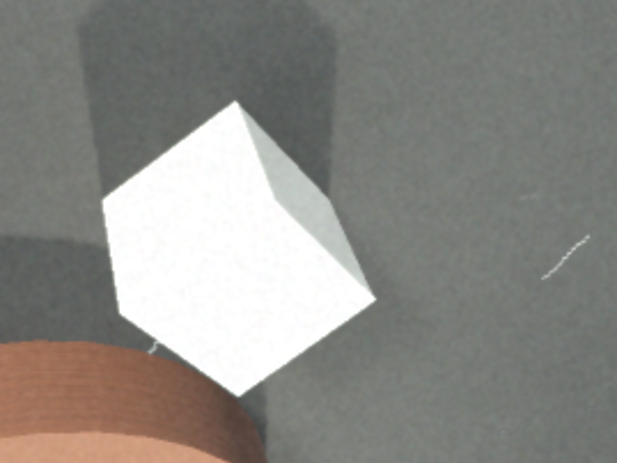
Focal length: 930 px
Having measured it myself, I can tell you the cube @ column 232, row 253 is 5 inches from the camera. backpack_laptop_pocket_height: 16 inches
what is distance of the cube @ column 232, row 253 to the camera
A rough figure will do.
5 inches
